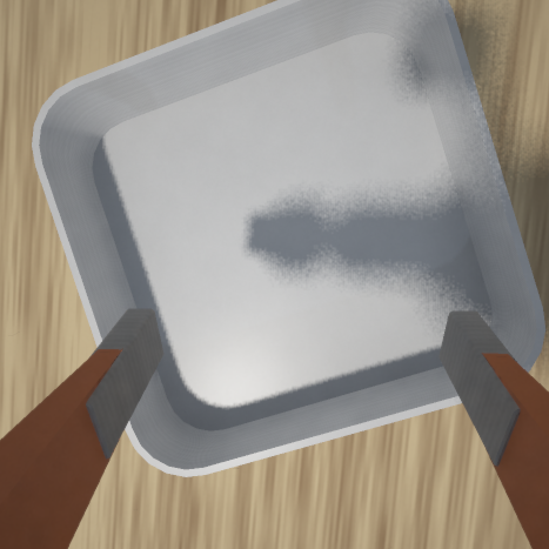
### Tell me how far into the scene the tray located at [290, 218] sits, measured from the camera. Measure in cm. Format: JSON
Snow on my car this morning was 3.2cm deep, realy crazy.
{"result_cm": 21.6}

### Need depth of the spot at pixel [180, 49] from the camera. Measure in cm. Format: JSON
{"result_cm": 18}

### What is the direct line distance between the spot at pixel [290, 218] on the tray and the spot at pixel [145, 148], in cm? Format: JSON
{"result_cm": 9.8}

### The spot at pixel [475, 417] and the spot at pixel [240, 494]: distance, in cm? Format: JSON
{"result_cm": 18.1}

